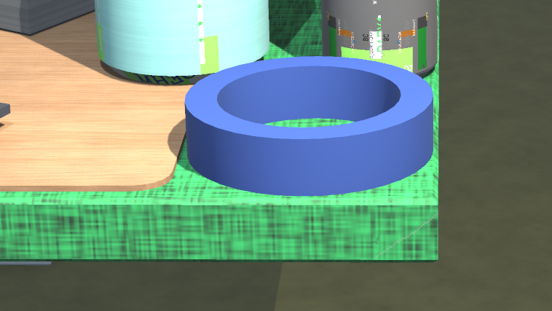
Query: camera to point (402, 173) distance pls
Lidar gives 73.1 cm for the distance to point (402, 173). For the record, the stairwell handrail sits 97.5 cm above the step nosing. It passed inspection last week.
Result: 73.1 cm
